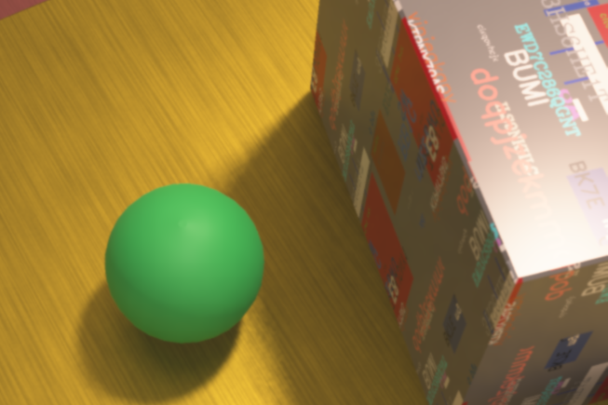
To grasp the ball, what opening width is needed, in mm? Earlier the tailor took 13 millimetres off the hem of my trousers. 39 millimetres
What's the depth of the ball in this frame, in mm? 303 millimetres
